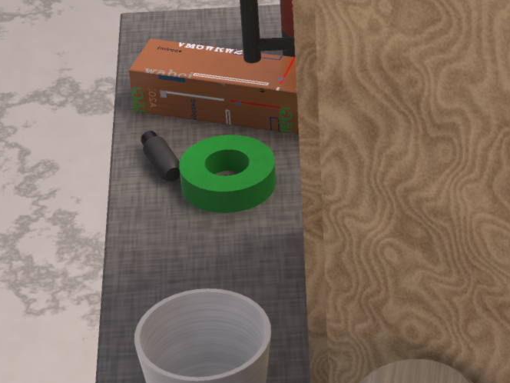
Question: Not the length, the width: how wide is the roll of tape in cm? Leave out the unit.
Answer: 6.7

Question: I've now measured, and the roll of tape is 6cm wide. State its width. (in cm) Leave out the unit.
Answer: 6

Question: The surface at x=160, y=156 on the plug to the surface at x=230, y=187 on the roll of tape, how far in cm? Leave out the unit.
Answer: 5.9

